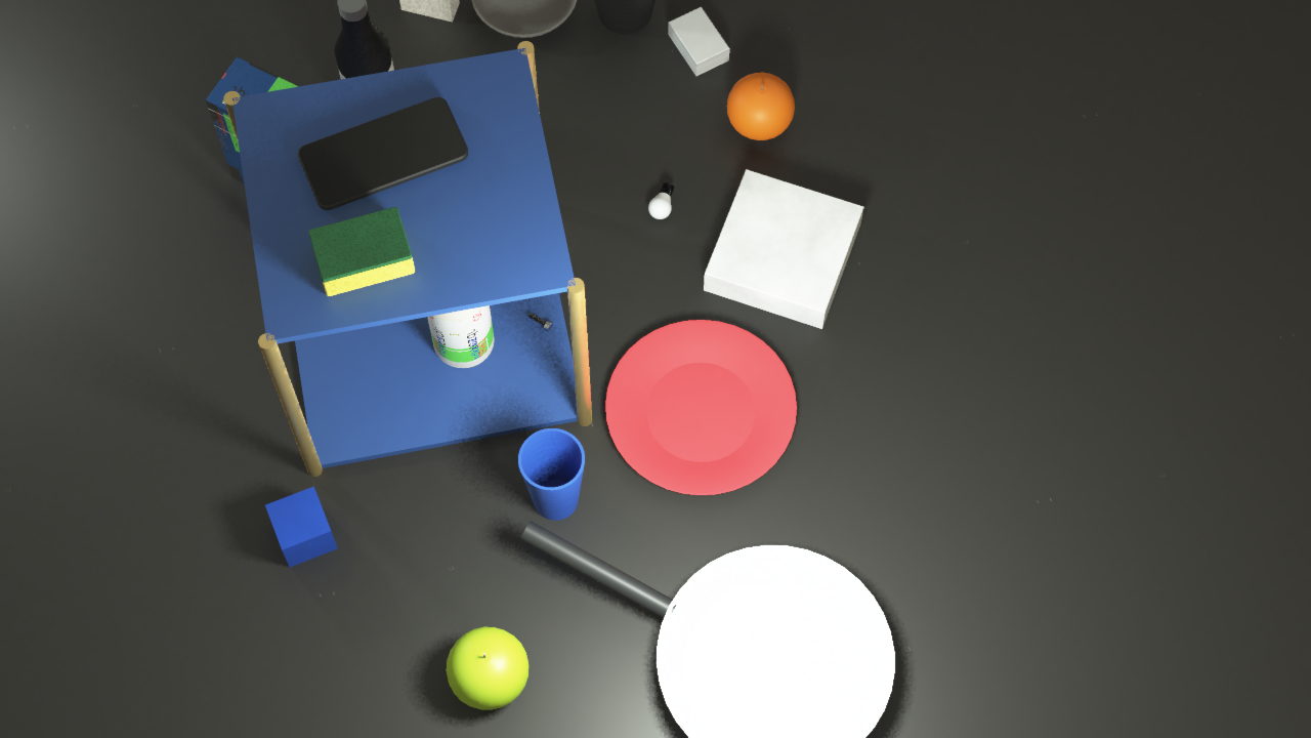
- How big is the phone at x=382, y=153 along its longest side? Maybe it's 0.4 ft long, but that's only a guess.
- 0.5 ft
